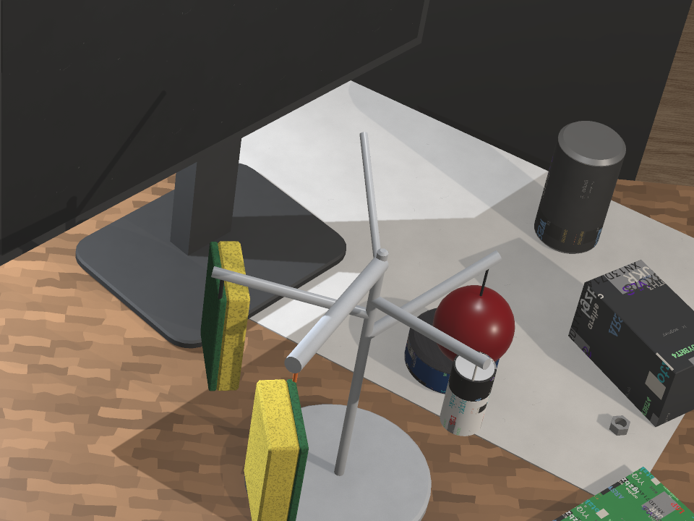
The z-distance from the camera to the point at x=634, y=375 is 1.6 m.
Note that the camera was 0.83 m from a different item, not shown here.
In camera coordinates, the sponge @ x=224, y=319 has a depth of 1.39 m.
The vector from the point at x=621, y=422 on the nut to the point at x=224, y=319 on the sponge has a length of 0.41 m.
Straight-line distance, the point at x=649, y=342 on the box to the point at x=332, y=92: 0.5 m.
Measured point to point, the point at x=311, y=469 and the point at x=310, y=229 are 0.3 m apart.
